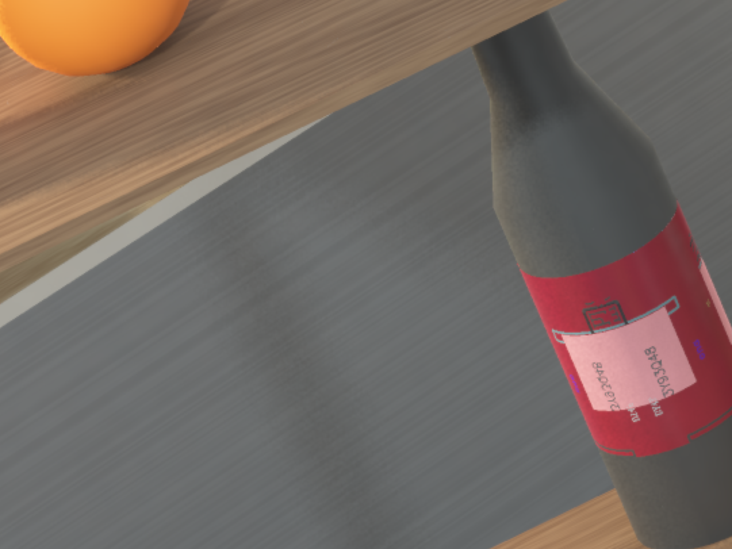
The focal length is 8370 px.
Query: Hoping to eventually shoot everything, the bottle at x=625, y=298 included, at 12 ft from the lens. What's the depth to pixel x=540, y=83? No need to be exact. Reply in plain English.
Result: That's 9 ft.
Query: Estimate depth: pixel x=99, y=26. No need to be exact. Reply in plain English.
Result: I'd say 9 ft.
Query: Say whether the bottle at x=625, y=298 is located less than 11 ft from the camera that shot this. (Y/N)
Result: Y.
